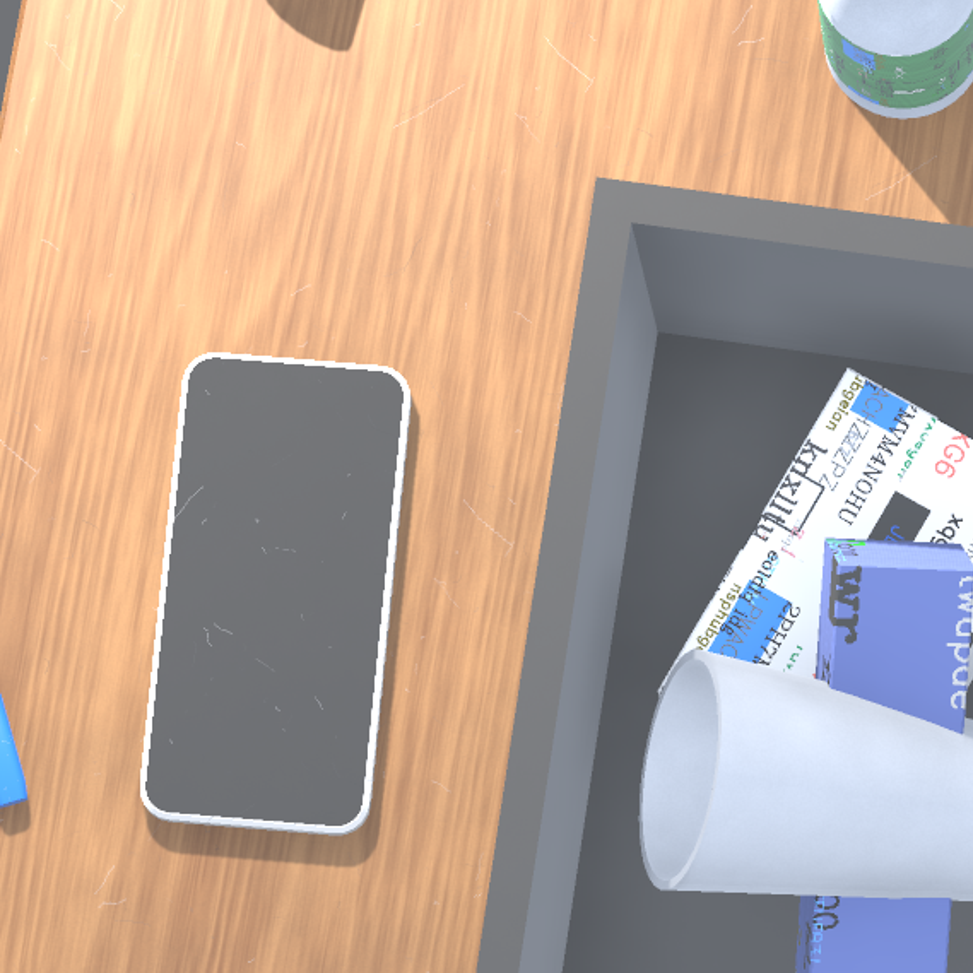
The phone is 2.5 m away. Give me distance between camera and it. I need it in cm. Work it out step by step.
Distance = 250.0 cm (from the question)
Answer: 250.0 cm
